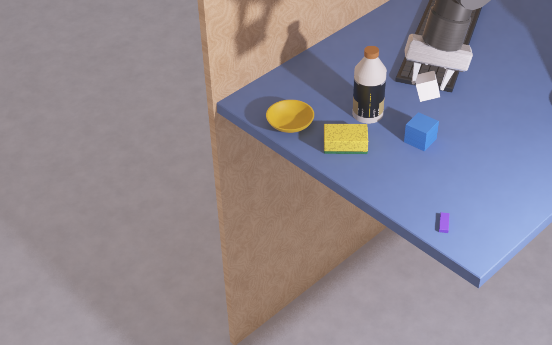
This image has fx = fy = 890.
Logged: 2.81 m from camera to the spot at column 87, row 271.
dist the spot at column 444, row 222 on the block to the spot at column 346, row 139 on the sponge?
Approximately 0.28 m
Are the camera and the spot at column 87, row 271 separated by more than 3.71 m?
No
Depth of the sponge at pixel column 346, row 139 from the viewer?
Approximately 1.83 m
